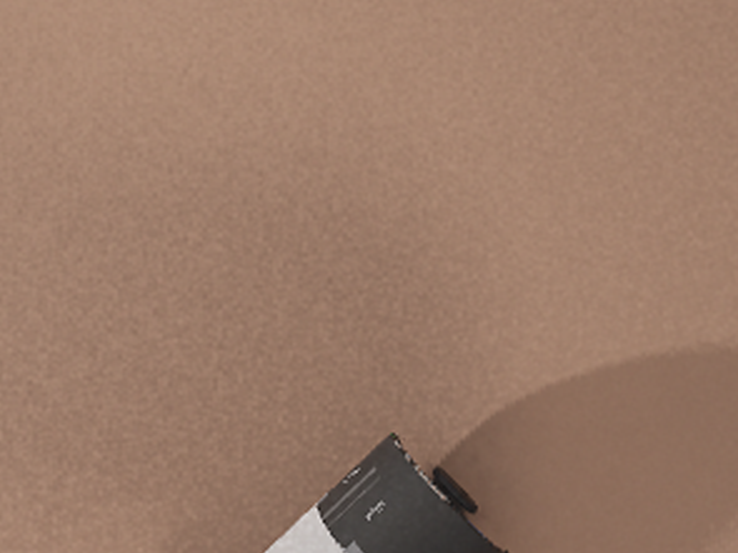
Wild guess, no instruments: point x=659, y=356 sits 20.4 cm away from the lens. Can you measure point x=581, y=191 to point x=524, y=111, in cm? 1.7 cm
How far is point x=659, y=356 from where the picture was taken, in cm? 16.4 cm
